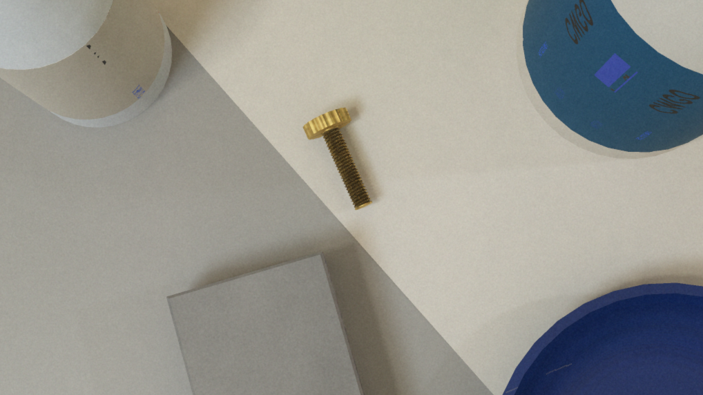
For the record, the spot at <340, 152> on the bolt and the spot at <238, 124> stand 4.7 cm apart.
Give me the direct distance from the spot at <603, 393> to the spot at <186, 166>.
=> 19.5 cm
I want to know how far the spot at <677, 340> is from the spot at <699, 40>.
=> 19.7 cm
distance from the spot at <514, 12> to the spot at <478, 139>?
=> 5.7 cm
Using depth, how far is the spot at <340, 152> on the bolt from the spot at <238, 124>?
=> 4.7 cm
